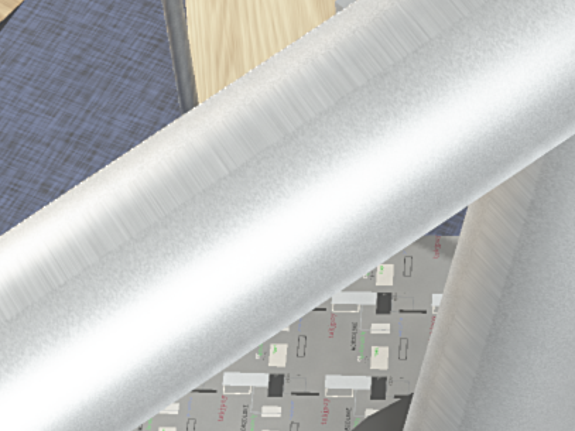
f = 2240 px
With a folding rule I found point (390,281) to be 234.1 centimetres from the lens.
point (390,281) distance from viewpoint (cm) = 234.1
